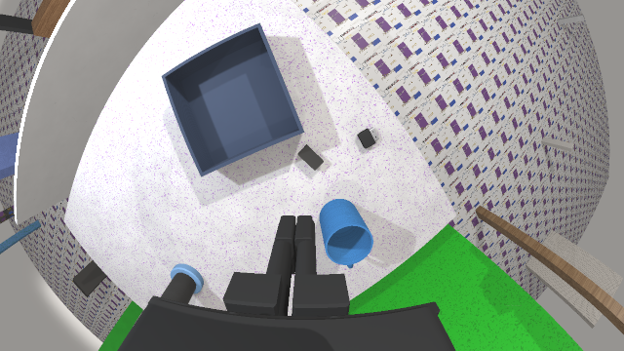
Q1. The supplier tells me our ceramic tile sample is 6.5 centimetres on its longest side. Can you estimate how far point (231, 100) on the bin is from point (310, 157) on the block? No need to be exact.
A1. 18 centimetres.

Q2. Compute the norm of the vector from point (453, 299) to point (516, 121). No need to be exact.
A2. 156 centimetres.

